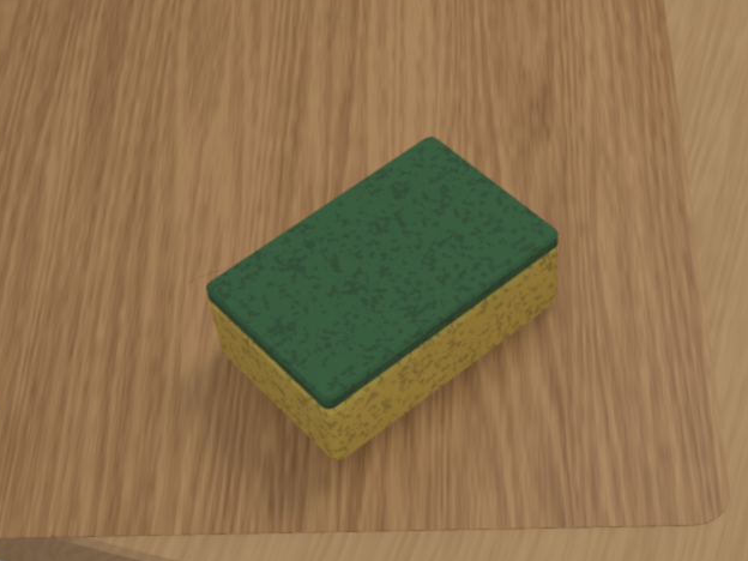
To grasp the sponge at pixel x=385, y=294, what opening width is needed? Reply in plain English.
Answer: Maybe 6.8 centimeters.
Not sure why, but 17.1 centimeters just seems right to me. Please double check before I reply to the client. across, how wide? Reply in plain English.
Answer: That'd be about 6.8 centimeters.
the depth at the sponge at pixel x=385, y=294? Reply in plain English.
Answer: 47.2 centimeters, roughly.
